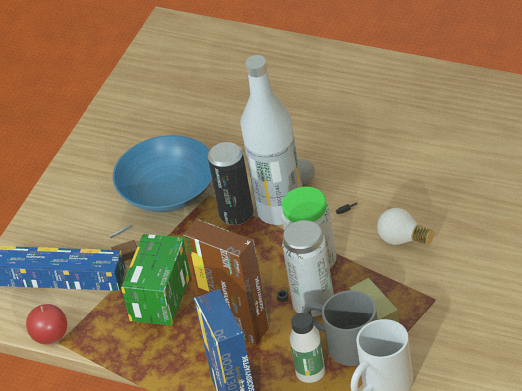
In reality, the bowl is 0.5 feet wide.
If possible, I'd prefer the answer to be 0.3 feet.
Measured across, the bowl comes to 0.5 feet.
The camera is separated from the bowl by 11.5 feet.
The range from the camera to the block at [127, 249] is 11.1 feet.
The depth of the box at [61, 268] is 10.9 feet.
